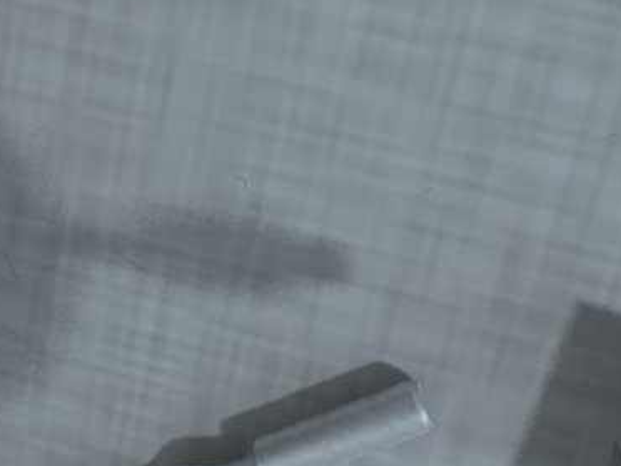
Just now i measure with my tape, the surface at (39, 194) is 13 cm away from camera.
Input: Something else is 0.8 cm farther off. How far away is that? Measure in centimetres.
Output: 13.8
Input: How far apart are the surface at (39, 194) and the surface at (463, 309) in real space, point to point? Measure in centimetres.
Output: 7.4
